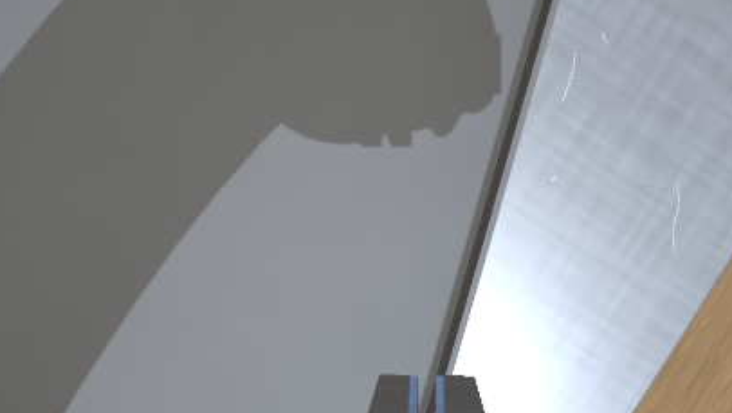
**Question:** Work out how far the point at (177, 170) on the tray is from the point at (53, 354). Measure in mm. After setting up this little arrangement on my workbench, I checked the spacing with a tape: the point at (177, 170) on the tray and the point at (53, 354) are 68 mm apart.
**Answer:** 68 mm

